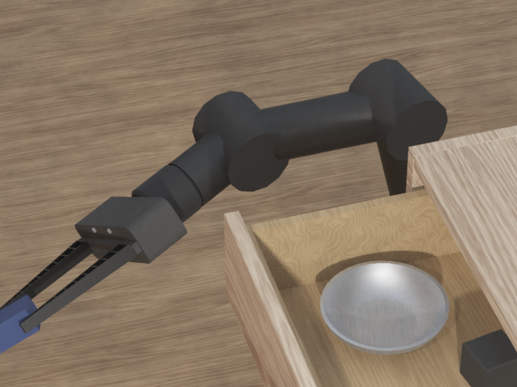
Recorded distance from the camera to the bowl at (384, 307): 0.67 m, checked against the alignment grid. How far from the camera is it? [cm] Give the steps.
Distance from the camera = 67.0 cm (given)
Answer: 67.0 cm
